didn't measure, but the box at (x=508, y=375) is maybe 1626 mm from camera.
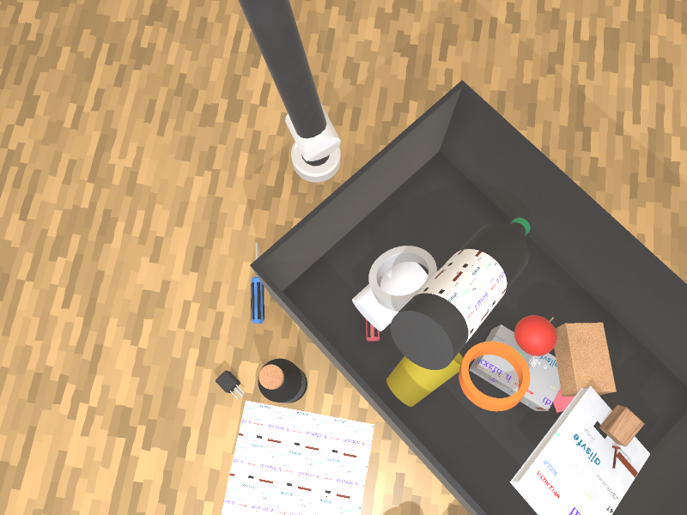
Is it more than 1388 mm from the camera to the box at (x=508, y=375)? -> No.
